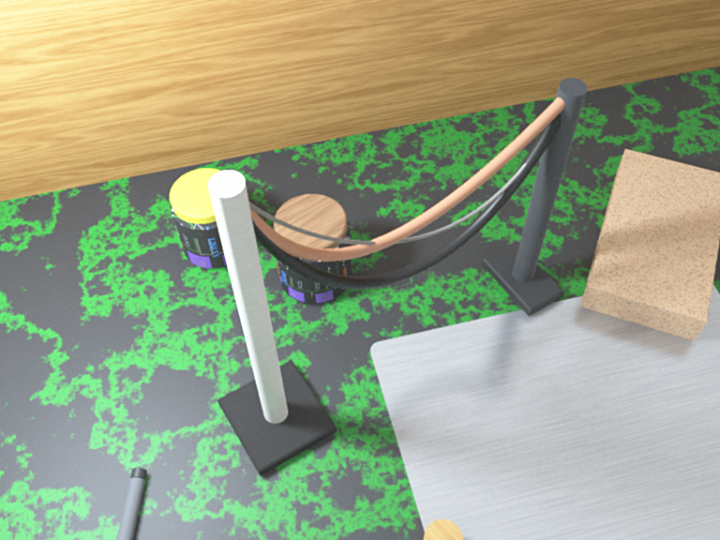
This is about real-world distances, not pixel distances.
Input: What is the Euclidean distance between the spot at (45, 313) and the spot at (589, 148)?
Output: 0.749 m
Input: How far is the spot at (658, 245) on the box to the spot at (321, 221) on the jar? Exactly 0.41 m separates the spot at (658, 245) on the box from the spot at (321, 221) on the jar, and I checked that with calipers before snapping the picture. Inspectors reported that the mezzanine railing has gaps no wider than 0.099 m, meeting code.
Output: It's 0.41 m, as stated.
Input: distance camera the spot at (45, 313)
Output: The depth is 0.946 m.
